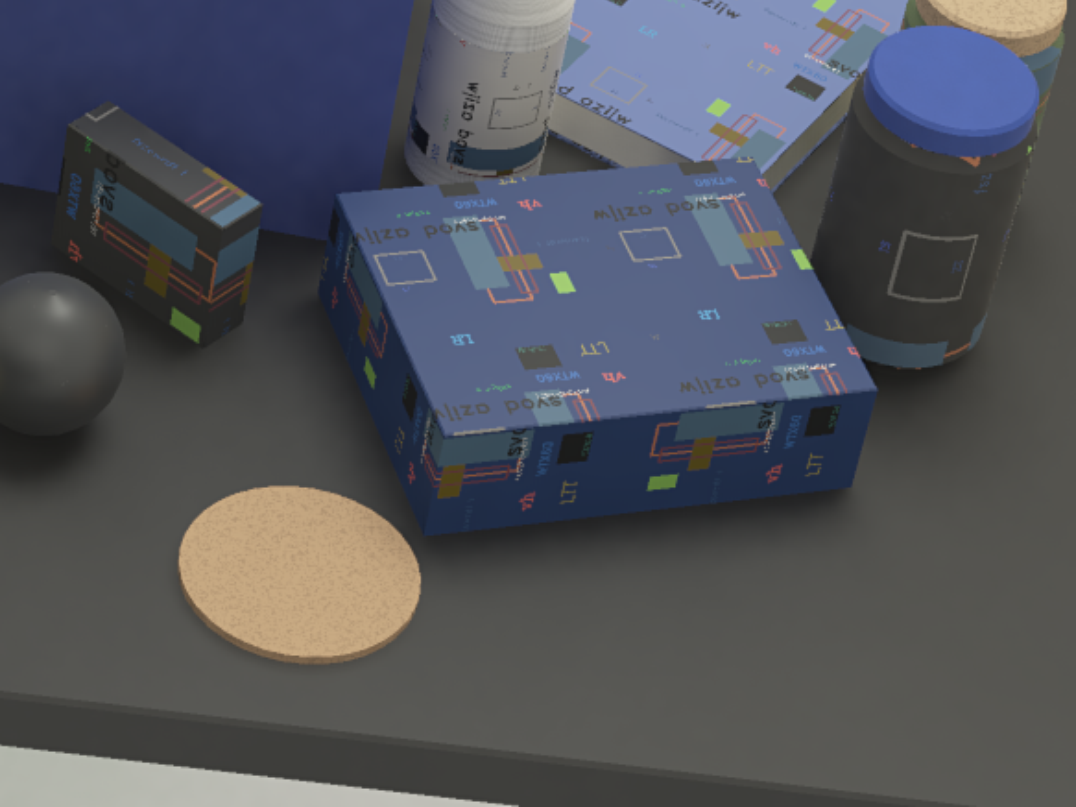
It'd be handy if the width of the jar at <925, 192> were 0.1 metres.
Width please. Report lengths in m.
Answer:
0.08 metres.
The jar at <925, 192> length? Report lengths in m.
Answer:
0.15 metres.
